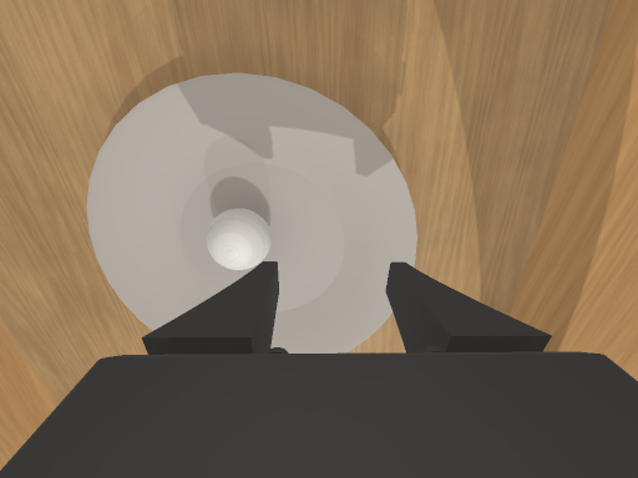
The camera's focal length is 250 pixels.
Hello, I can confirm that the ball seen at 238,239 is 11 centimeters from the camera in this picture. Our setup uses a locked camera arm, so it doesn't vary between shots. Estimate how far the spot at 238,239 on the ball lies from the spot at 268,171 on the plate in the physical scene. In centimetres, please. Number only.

4

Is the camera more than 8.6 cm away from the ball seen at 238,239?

Yep.

